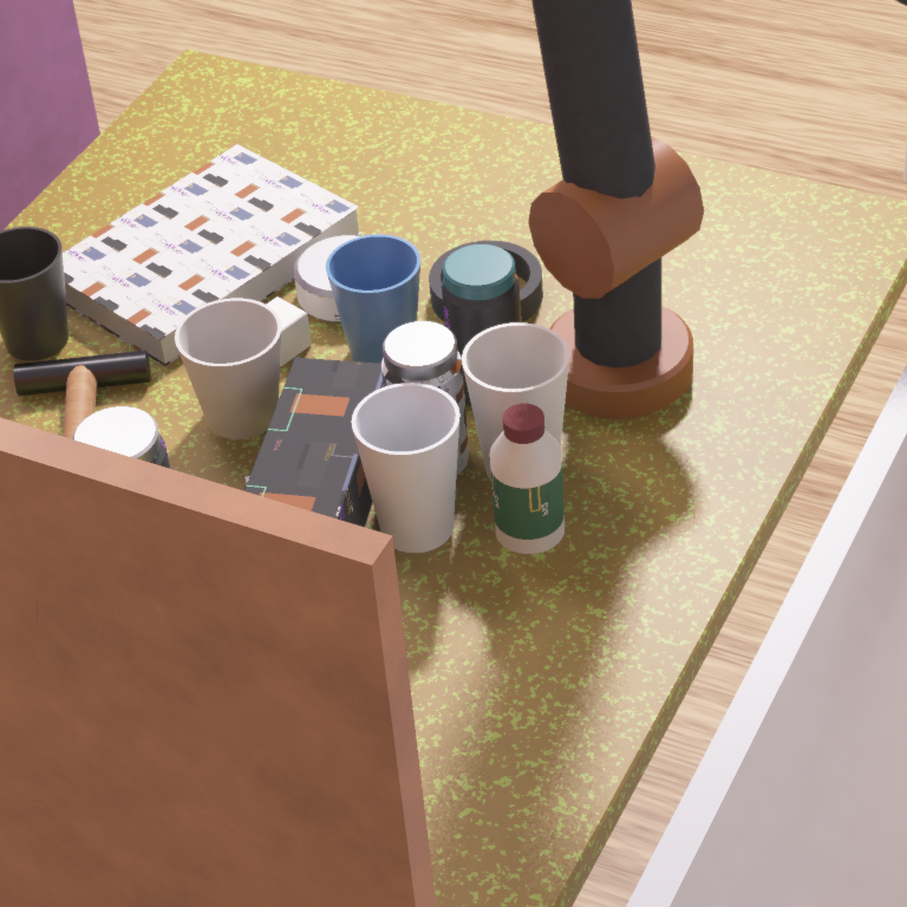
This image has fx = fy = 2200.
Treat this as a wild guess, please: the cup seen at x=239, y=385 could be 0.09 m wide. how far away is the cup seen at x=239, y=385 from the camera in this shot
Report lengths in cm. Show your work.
Actual span ≈ 7.3 cm
Edges: (186, 369), (279, 369)
Span in pixels = 279 − 186 = 93 px
Depth = focal length × actual span / span in pixels = 2200 × 7.3 / 93 = 172.7 cm
